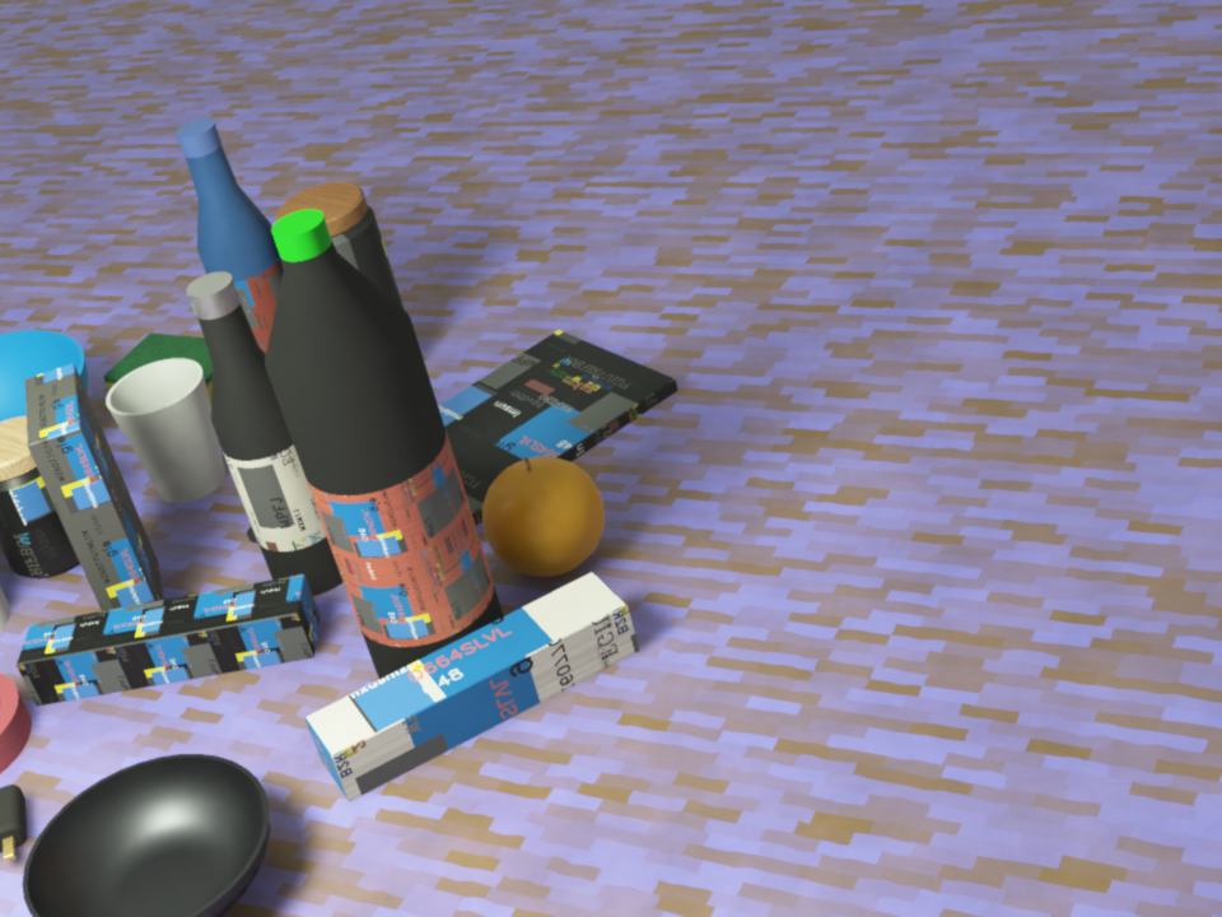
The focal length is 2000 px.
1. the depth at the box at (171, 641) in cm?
130 cm
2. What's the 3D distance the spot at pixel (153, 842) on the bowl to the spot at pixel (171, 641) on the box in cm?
15.7 cm
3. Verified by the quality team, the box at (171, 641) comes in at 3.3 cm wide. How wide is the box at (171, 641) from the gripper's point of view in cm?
3.3 cm
